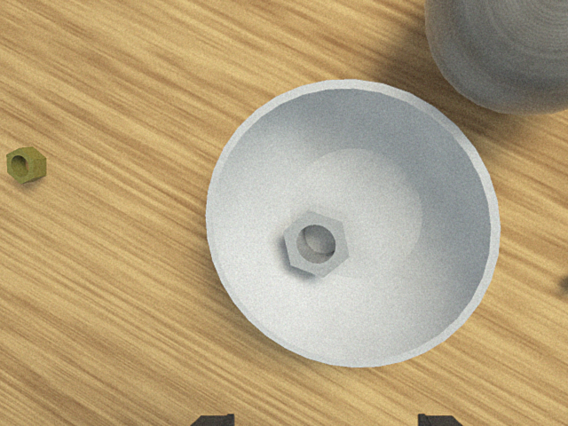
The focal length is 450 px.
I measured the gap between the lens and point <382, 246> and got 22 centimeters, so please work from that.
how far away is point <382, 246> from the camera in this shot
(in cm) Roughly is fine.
22 centimeters
